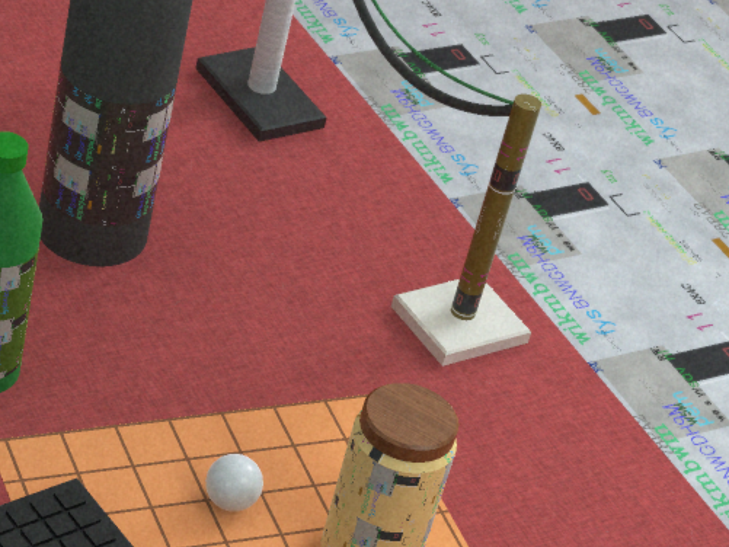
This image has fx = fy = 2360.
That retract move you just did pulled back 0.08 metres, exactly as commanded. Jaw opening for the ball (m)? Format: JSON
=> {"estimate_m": 0.04}
